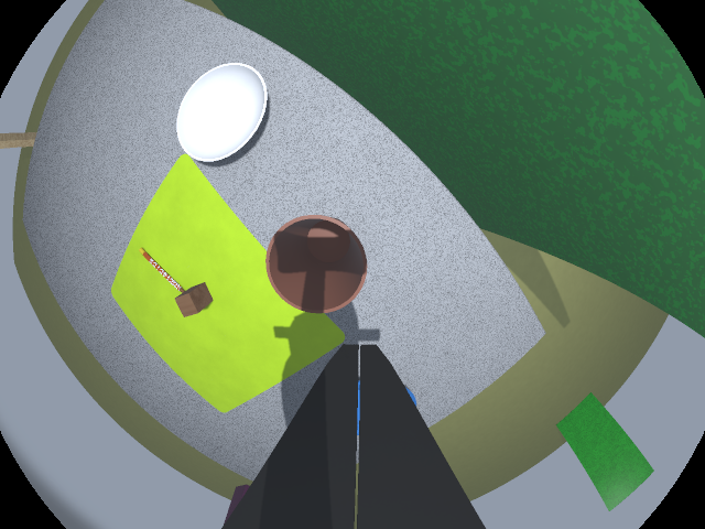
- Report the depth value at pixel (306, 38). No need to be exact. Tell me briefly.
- In camera coordinates, pixel (306, 38) has a depth of 46 cm.
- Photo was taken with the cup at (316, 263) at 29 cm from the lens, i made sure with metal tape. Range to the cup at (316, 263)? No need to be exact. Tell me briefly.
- The depth of the cup at (316, 263) is 29 cm.
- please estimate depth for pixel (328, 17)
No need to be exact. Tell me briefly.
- Along the camera's viewing axis, pixel (328, 17) is 32 cm out.
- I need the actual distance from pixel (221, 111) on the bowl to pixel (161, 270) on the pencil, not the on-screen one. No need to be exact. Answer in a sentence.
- The direct distance between pixel (221, 111) on the bowl and pixel (161, 270) on the pencil works out to 26 cm.
